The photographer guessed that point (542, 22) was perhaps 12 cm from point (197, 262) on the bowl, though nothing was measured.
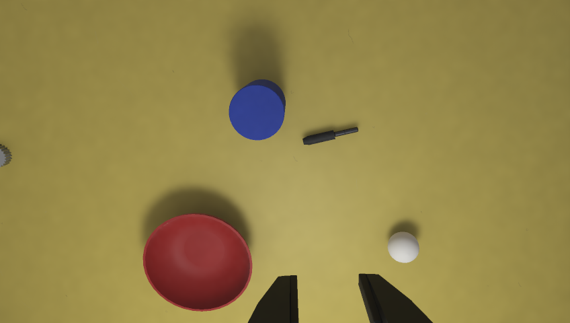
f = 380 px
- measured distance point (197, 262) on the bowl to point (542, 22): 52.3 cm
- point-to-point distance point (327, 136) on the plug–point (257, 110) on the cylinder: 11.4 cm
